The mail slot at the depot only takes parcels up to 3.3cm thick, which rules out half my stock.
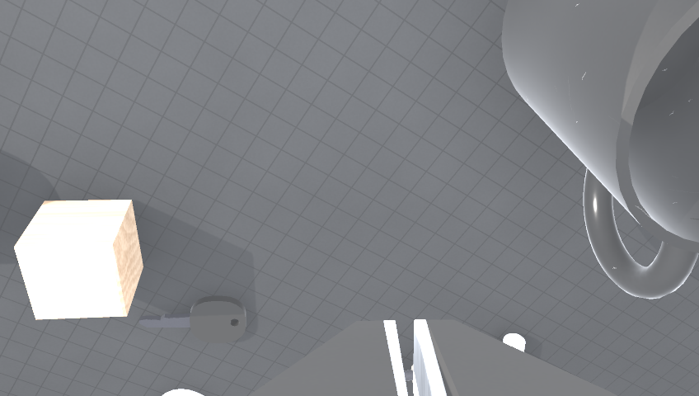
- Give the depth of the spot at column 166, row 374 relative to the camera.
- 27.4cm
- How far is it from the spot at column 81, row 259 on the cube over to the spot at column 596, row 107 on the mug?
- 16.5cm
